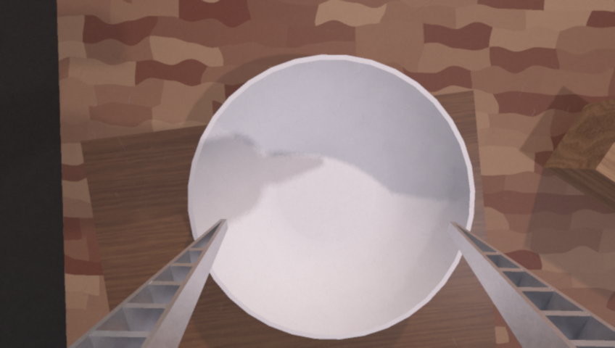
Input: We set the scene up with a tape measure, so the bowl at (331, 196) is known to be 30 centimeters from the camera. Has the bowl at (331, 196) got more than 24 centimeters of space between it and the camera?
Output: yes
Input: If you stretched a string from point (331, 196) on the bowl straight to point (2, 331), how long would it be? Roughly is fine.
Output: It comes to 84 centimeters.
